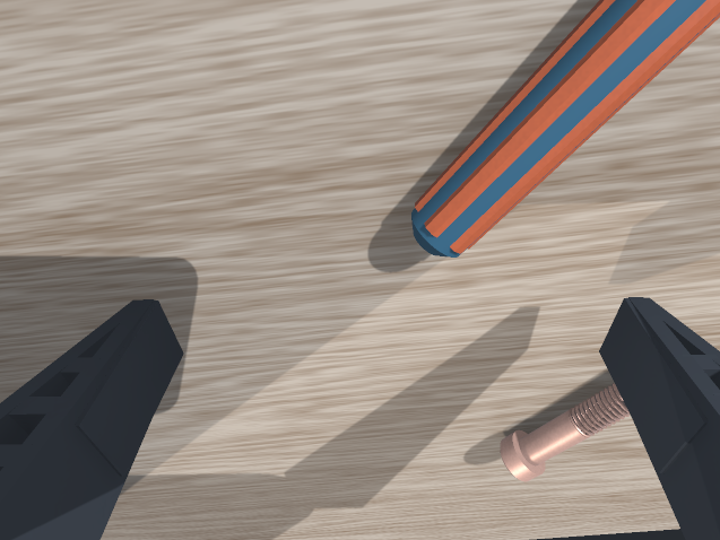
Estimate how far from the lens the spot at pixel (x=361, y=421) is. It's 0.15m away.
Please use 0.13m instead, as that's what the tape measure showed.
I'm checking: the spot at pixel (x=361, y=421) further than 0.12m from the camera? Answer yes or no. yes
